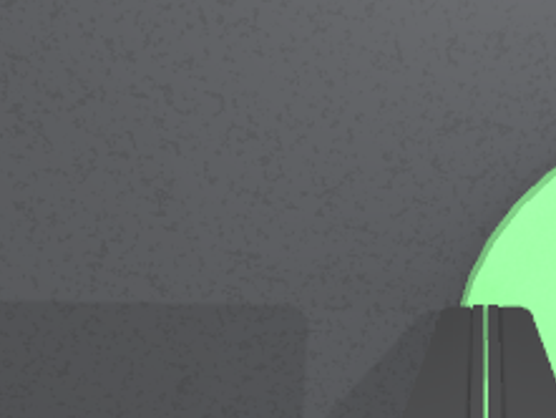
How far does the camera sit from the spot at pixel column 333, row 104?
Around 12.2 centimeters.
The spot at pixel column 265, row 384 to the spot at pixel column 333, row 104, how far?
Around 5.2 centimeters.
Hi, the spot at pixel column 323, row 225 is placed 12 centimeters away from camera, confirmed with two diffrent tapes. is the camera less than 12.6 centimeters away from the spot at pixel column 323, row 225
Yes.
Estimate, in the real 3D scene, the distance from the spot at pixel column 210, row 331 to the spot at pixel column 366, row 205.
Around 3.4 centimeters.
